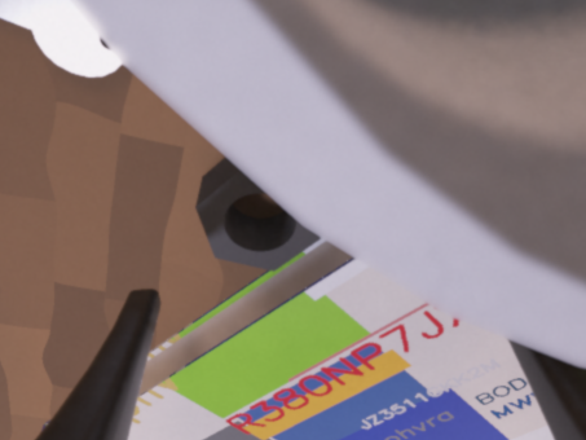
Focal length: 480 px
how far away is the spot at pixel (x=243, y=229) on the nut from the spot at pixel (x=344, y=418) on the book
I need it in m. 0.073
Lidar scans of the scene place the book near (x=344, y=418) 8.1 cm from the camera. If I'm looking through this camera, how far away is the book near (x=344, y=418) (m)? 0.081
